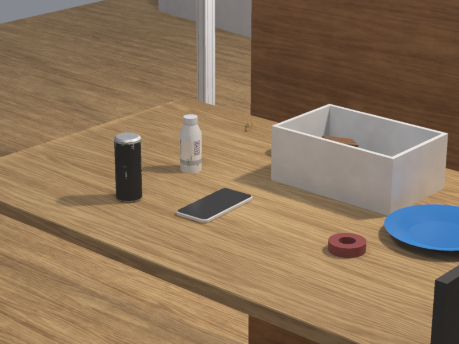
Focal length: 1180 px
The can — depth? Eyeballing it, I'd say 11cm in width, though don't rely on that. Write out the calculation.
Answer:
Real size ≈ 5.2 cm
Opposite edges: (114, 168), (141, 167)
Size in the image = √((141 - 114)² + (168 - 167)²) = 27 px
Depth = focal length × real size / size in the image = 1180 × 5.2 / 27 = 227.3 cm
